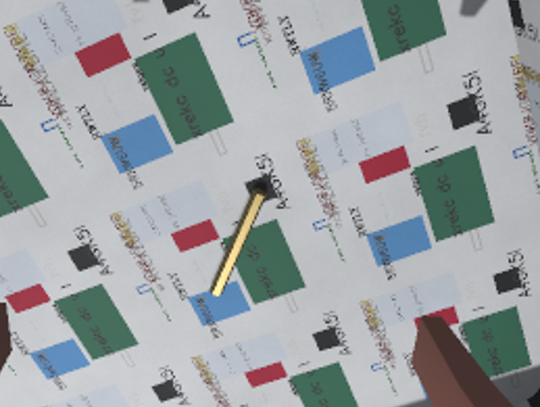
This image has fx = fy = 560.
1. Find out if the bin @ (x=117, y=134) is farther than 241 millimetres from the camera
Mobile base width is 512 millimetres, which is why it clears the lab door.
Nope.
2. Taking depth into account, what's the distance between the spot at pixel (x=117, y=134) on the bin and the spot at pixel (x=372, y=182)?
94 millimetres
